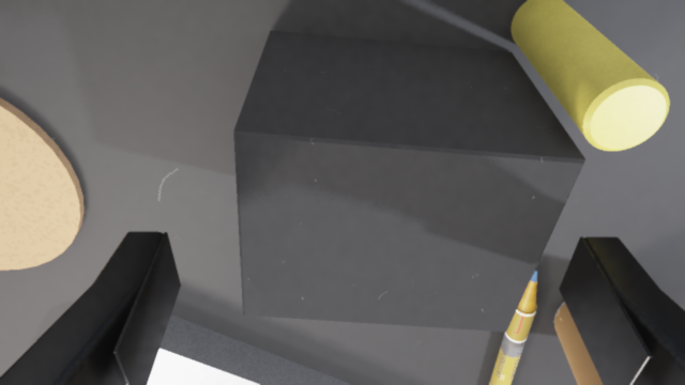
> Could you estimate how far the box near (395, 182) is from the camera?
0.125 m
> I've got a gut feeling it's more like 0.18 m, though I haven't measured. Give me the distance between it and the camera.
0.125 m
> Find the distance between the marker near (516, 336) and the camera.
0.259 m
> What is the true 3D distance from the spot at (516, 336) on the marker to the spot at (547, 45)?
0.168 m
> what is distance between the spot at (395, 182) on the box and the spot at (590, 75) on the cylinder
0.054 m
